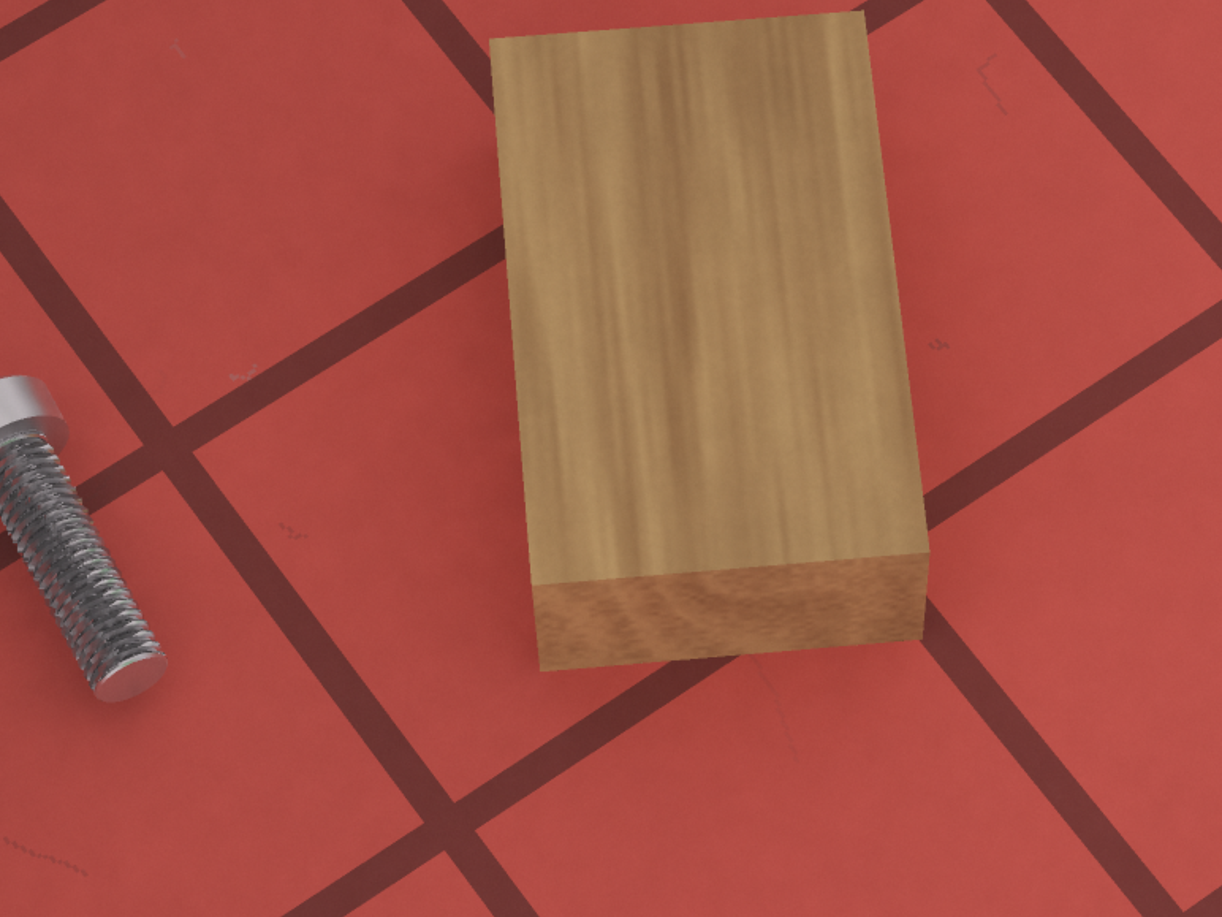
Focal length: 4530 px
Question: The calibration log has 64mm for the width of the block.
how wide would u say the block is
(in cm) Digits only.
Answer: 6.4

